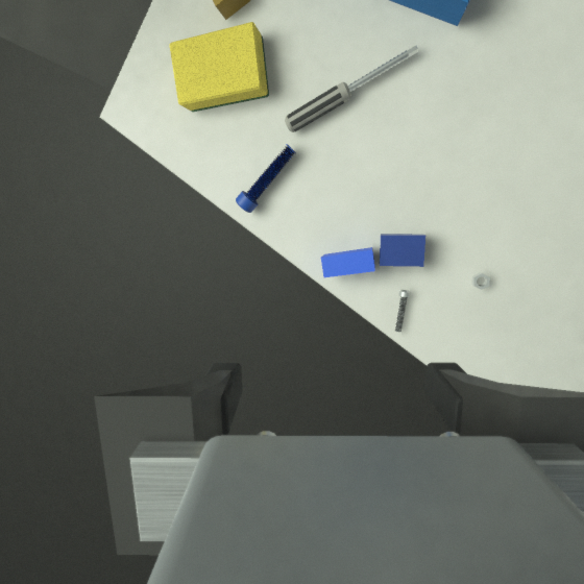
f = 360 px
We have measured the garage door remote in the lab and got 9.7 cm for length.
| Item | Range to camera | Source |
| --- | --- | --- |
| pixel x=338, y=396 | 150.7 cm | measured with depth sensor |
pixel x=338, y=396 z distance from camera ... 150.7 cm.
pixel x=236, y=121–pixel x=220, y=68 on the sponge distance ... 6.6 cm.
